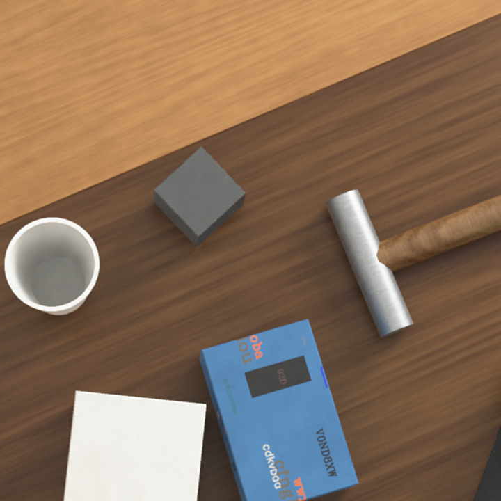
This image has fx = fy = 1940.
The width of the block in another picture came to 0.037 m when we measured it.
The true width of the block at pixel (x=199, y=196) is 0.05 m.
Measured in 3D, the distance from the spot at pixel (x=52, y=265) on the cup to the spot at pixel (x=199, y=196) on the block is 0.13 m.
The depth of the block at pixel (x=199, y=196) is 1.44 m.
